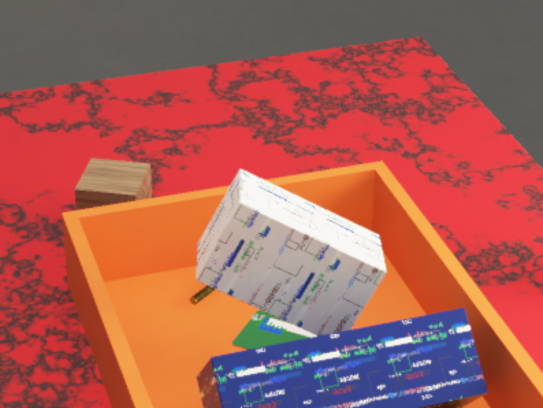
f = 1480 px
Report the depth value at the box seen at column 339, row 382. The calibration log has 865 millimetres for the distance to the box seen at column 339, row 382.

865 millimetres

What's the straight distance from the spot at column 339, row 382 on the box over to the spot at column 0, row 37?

roughly 2223 millimetres

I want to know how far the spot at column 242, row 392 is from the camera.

roughly 851 millimetres

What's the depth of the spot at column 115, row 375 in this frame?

roughly 898 millimetres

